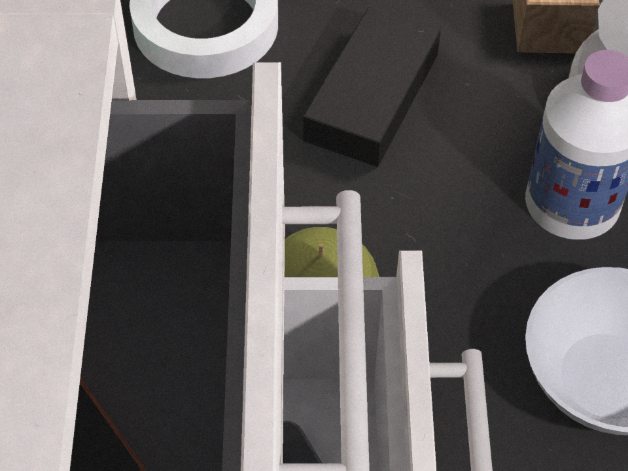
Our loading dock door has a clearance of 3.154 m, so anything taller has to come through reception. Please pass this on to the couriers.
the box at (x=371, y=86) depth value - 0.884 m
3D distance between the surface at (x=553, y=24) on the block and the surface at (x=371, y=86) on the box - 0.143 m
